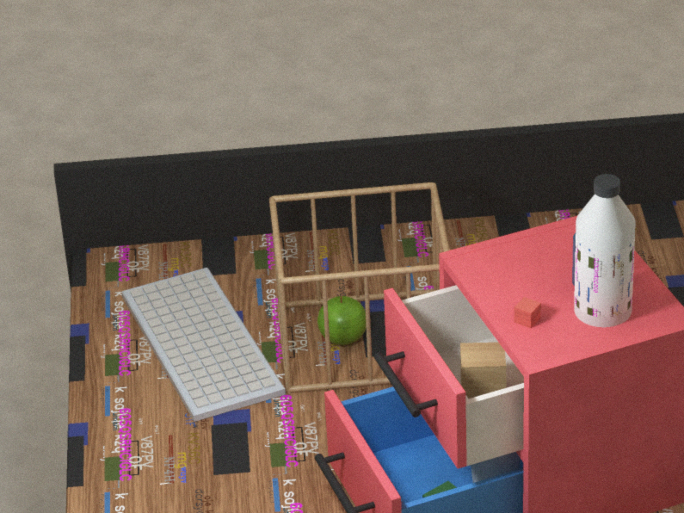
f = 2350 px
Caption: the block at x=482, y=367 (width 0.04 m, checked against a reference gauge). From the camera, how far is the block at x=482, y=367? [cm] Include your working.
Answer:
True size = 4.0 cm (given)
Opposite edges: (461, 370), (505, 369)
Size in the image = √((505 − 461)² + (370 − 369)²) = 44 px
Depth = focal length × true size ÷ size in the image = 2350 × 4.0 ÷ 44 = 213.6 cm
